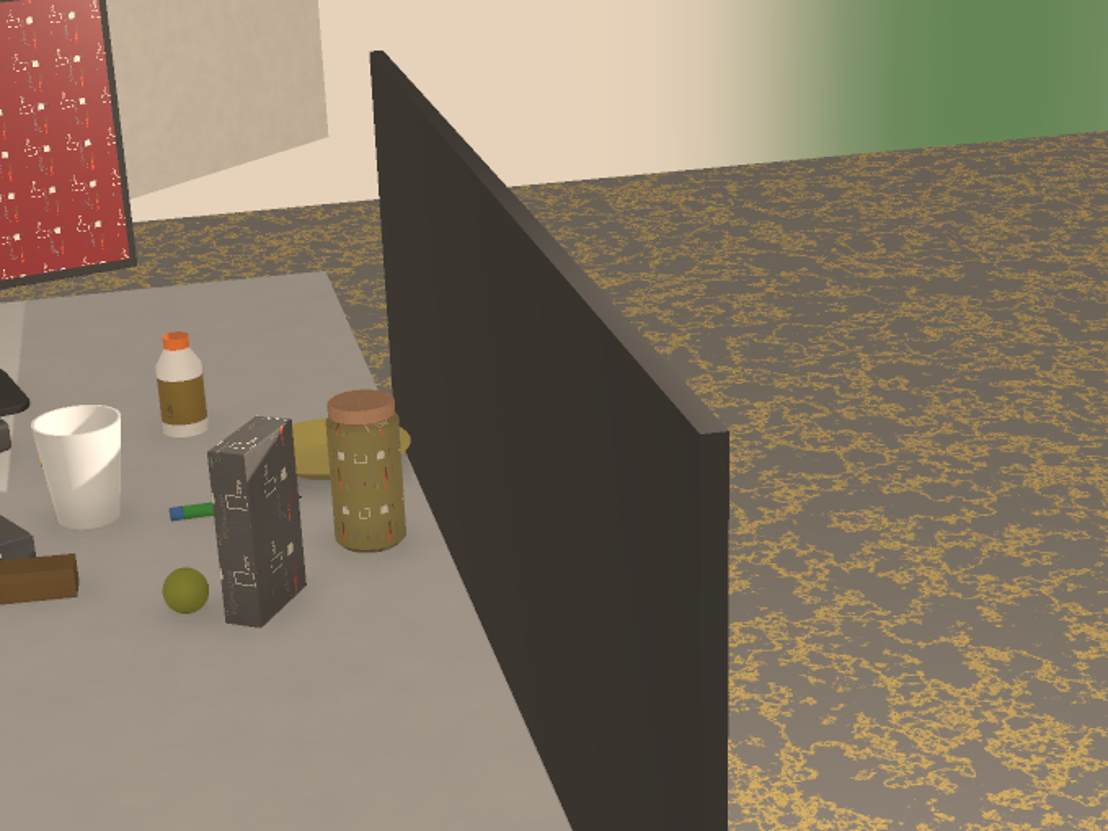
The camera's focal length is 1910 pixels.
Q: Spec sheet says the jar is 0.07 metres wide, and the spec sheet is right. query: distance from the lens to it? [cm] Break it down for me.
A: True size = 7.0 cm (from the question)
Endpoints: (329, 474), (399, 468)
Size in the image = sqrt((399 - 329)**2 + (474 - 468)**2) = 70 px
Depth = focal length * true size / size in the image = 1910 * 7.0 / 70 = 191.0 cm
